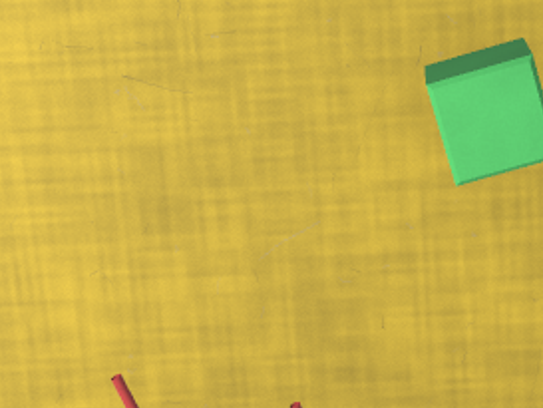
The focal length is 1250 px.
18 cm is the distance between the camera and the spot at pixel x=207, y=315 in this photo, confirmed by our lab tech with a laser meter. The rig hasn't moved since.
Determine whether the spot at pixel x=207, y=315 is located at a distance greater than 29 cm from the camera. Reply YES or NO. NO
